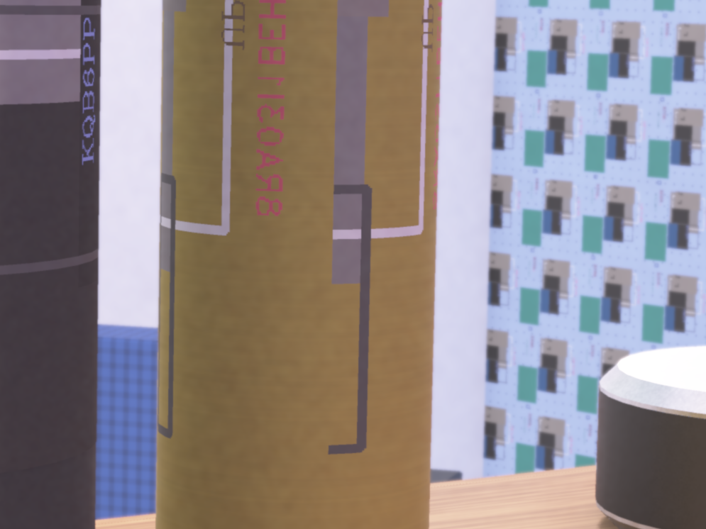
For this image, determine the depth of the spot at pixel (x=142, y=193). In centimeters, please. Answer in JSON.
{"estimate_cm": 445.1}

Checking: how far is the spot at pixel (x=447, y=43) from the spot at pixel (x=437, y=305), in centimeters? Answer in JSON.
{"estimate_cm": 52.1}

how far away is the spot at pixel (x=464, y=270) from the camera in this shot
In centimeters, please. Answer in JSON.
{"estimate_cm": 505.4}

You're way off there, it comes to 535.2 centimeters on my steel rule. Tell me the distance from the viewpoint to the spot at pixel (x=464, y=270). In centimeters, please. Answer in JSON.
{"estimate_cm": 535.2}

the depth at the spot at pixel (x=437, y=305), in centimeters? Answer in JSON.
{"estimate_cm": 530.4}

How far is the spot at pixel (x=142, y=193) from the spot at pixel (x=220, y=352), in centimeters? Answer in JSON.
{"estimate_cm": 424.1}

